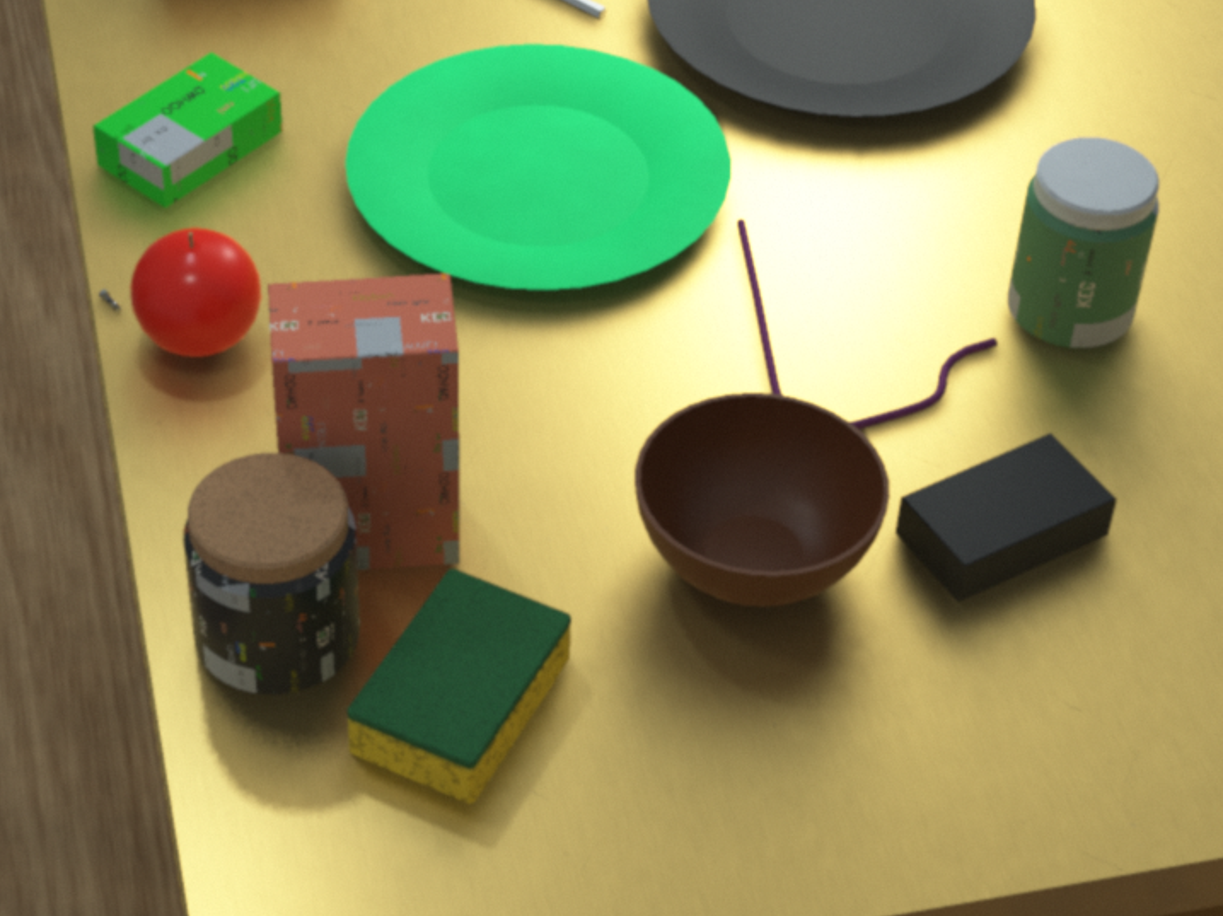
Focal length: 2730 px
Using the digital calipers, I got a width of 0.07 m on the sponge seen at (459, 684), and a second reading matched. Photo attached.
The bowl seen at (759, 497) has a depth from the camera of 1.36 m.
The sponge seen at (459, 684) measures 0.07 m across.
